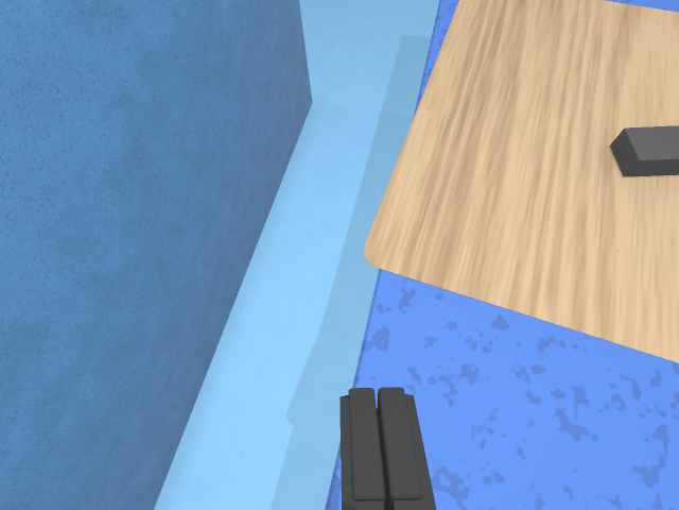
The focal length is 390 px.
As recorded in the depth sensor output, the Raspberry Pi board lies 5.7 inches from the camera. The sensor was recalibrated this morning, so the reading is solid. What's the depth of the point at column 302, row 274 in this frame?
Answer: Close to 36.5 inches.
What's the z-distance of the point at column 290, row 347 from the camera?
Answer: Roughly 33.4 inches.
